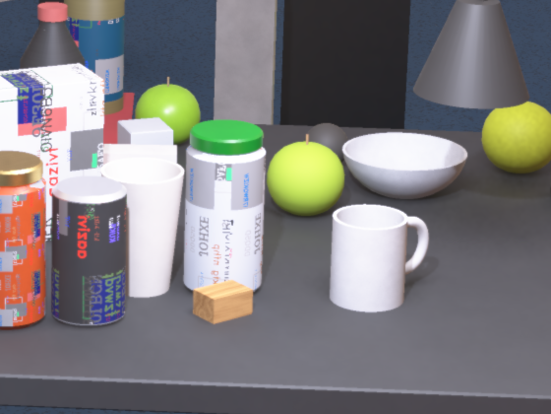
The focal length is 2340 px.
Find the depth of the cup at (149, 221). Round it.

2.1 meters

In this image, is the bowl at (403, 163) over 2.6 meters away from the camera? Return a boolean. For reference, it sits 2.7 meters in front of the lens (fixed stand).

true

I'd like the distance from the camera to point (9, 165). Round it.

2.2 meters

